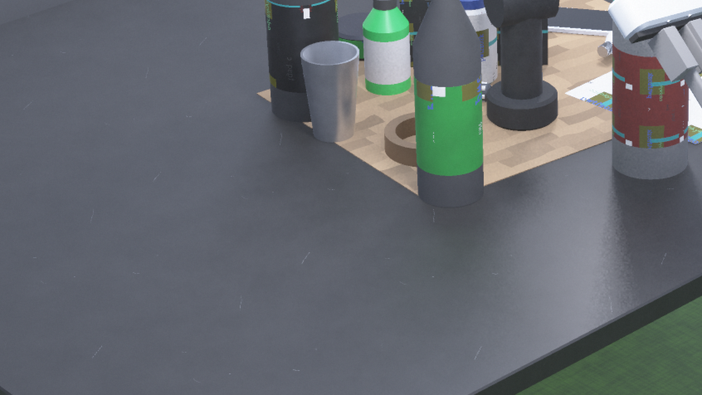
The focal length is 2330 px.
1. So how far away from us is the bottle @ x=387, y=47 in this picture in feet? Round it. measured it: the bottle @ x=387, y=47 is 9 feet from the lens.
9 feet.
